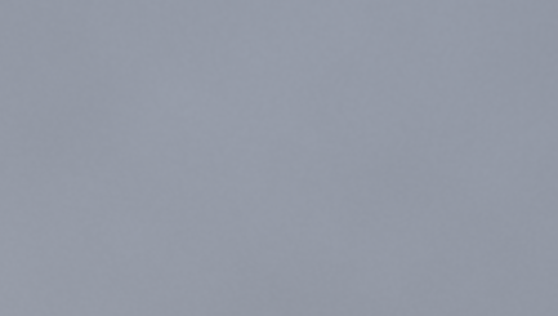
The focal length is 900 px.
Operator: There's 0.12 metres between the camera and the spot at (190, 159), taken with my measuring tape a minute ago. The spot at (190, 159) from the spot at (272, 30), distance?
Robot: Around 0.02 metres.
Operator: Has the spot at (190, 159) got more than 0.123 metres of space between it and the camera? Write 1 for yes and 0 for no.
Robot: 0
